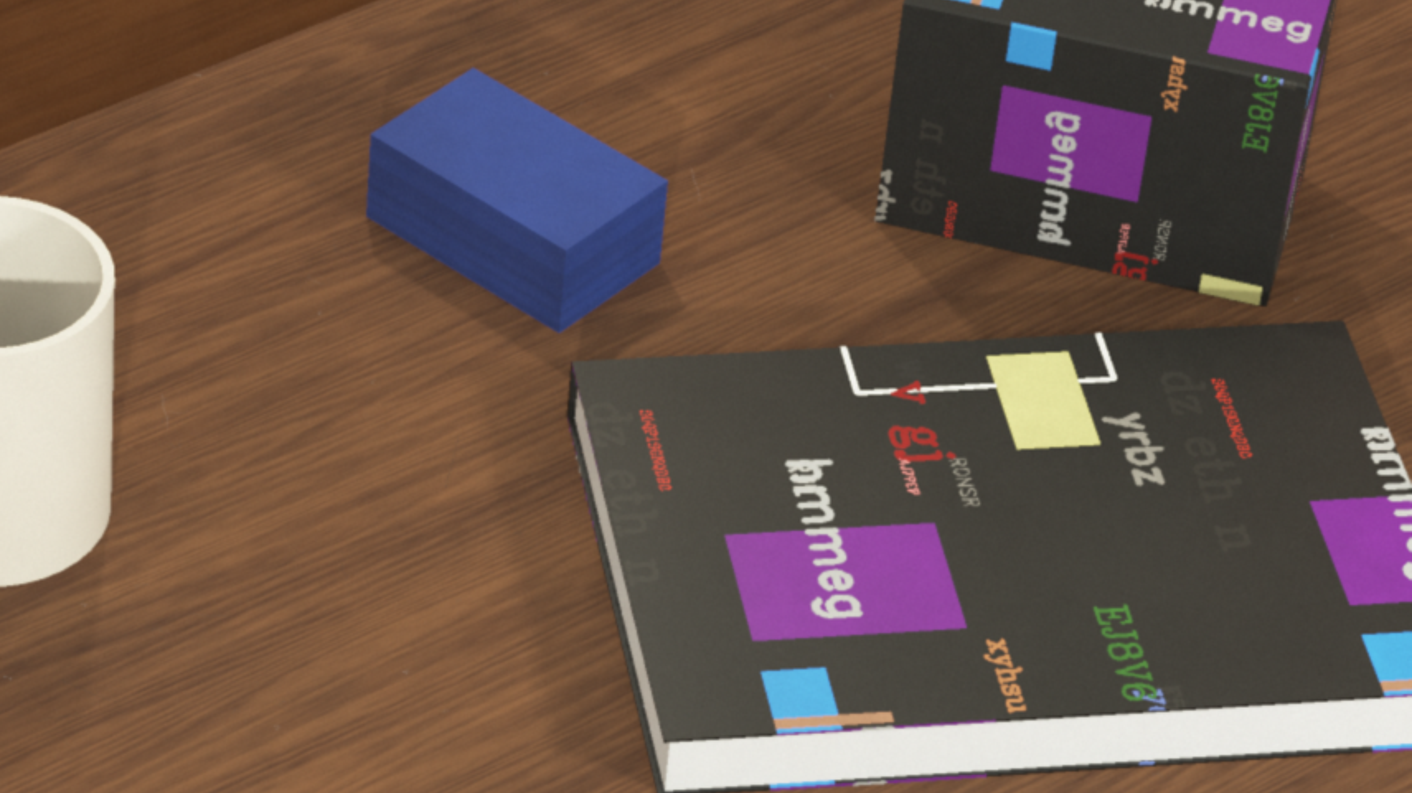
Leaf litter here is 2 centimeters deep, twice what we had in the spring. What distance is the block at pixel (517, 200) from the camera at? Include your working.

Actual span ≈ 8.5 cm
Edge pixels: (388, 122), (641, 274)
Span in pixels = sqrt((641 - 388)^2 + (274 - 122)^2) = 295 px
Focal length ≈ 5540 px
Distance = focal length * actual span / span in pixels = 5540 * 8.5 / 295 = 159.6 cm
